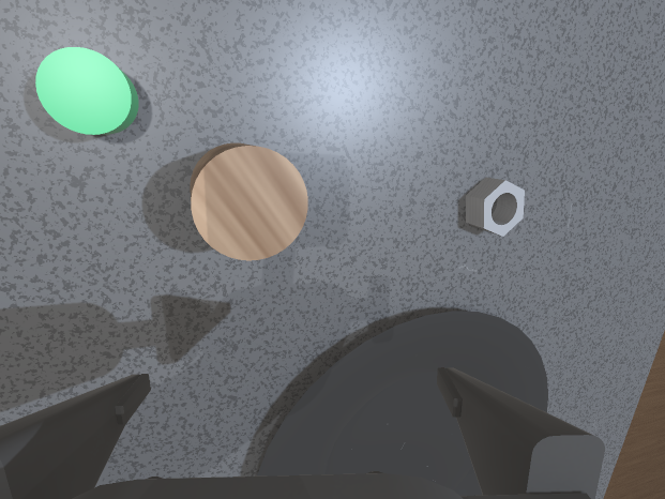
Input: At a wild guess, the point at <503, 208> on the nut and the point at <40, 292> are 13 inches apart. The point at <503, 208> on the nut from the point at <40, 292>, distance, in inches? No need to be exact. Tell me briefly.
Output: ~10 inches
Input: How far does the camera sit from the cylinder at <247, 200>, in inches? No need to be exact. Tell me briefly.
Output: Estimated at 6 inches.
